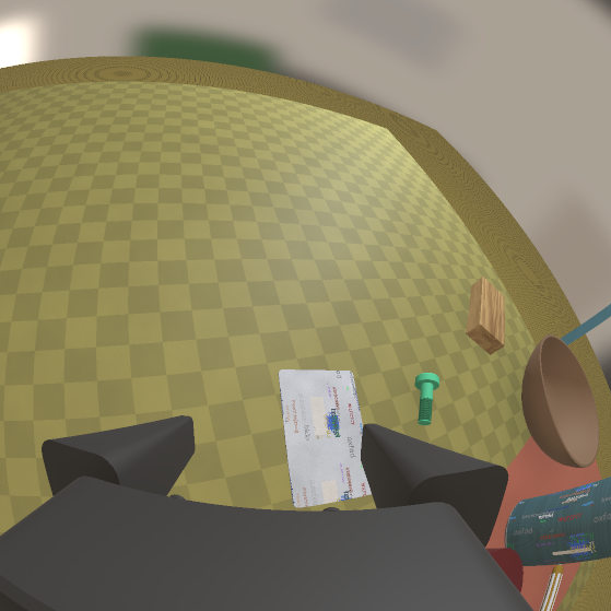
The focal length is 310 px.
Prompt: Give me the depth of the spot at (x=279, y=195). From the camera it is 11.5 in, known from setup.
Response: 11.5 in

